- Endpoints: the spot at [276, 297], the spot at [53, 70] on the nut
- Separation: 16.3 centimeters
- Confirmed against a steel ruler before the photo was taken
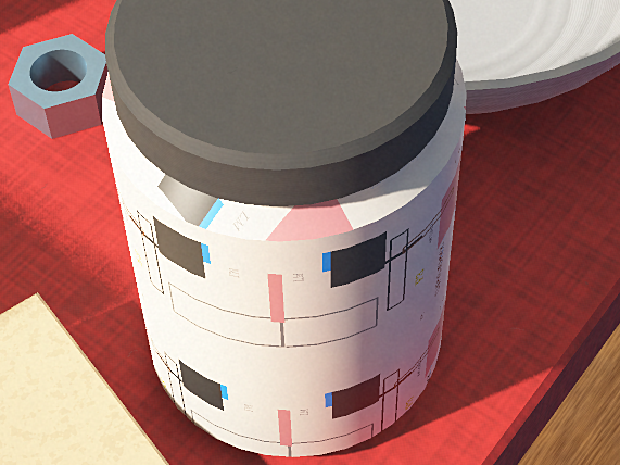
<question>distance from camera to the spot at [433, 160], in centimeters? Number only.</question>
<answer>27.5</answer>
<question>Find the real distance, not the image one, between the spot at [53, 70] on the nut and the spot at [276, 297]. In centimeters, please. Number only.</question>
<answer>16.3</answer>
